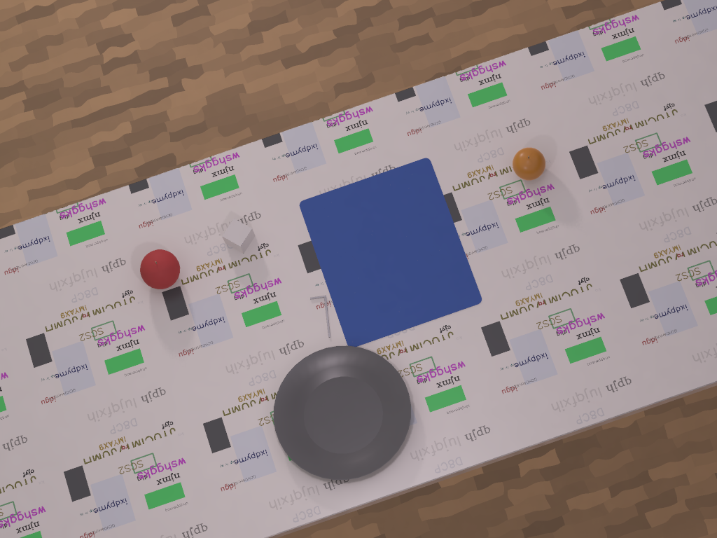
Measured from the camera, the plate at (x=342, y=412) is 4.02 metres away.
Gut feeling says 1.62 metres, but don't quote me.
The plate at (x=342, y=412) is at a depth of 4.02 metres.
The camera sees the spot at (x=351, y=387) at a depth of 4.03 metres.
